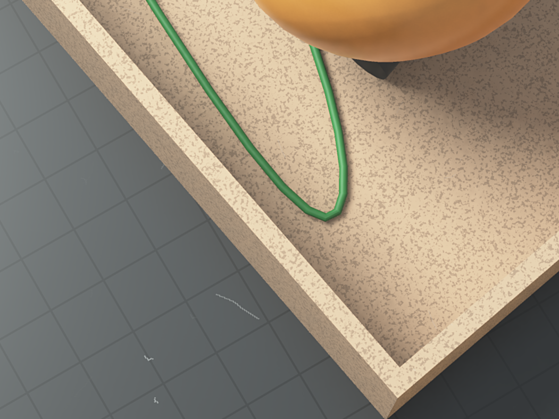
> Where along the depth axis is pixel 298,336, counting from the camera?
82.5 cm
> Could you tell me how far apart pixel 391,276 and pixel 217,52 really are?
12.5 cm
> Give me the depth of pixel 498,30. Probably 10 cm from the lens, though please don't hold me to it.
85.2 cm
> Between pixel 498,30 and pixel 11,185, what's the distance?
22.4 cm
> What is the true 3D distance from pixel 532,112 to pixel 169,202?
16.3 cm
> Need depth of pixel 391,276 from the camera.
82.8 cm
